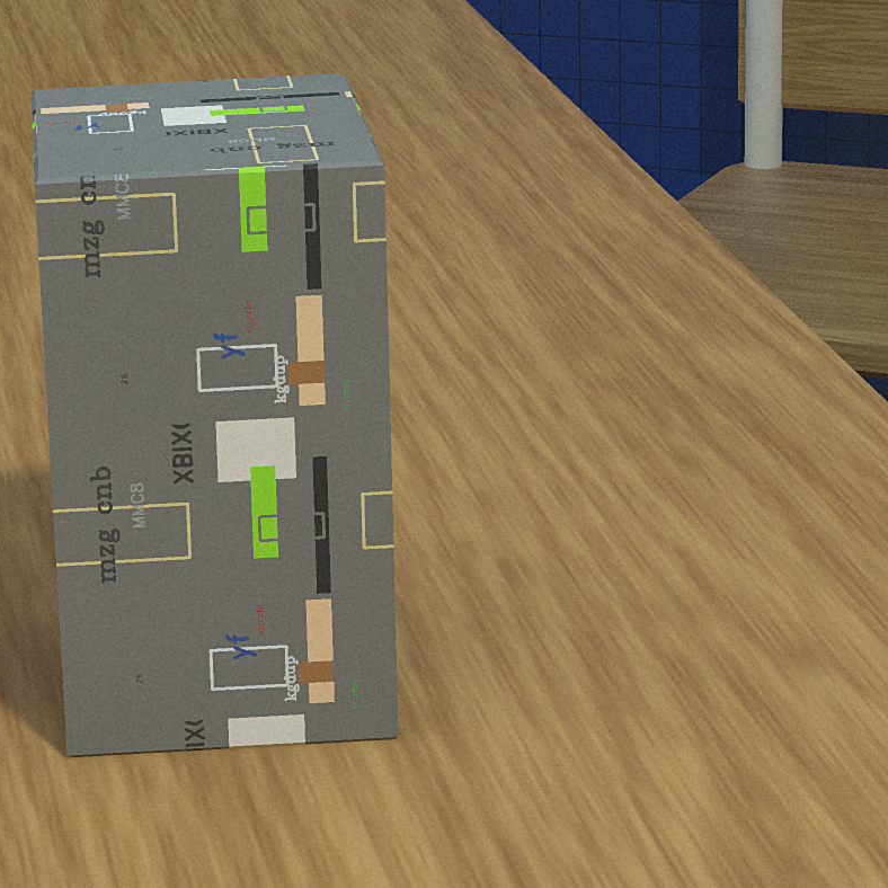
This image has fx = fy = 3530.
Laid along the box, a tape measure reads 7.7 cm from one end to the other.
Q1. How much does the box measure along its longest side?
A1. 7.7 cm.

